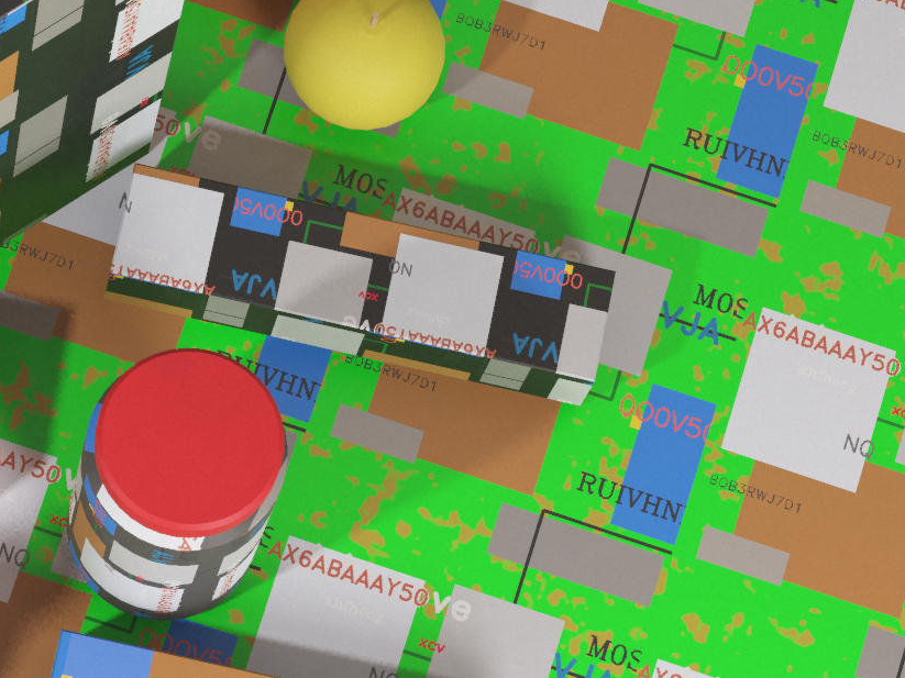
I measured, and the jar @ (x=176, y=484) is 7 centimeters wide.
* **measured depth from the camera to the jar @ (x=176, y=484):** 169 centimeters
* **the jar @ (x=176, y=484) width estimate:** 7 centimeters
